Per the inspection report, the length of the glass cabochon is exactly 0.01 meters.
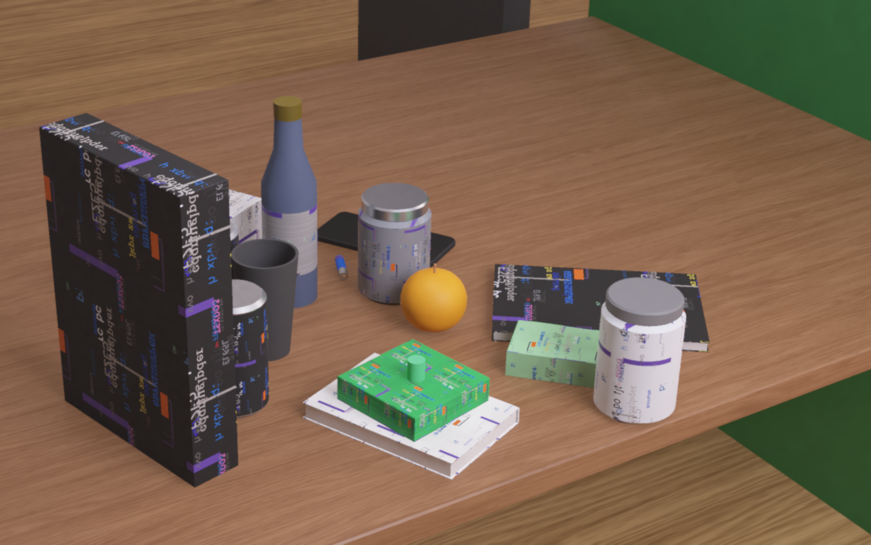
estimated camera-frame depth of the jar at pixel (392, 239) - 1.68 meters
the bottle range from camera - 1.65 meters
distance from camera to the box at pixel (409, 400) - 1.46 meters
